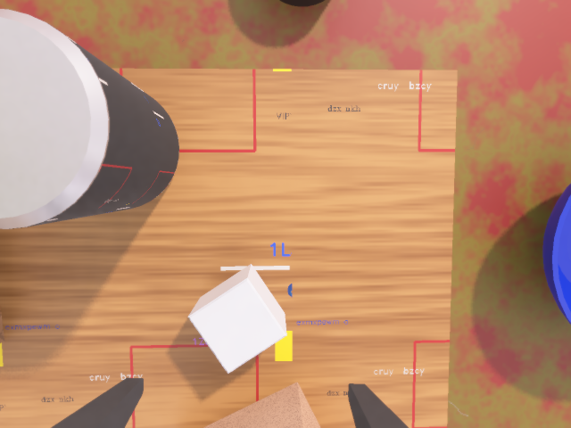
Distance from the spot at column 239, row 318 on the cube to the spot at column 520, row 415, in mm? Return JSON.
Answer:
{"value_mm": 205}
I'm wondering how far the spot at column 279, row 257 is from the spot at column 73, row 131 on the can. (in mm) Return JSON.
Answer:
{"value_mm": 145}
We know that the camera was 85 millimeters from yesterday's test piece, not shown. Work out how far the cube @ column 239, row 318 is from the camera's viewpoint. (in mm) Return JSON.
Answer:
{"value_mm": 208}
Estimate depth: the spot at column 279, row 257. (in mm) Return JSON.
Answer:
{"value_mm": 246}
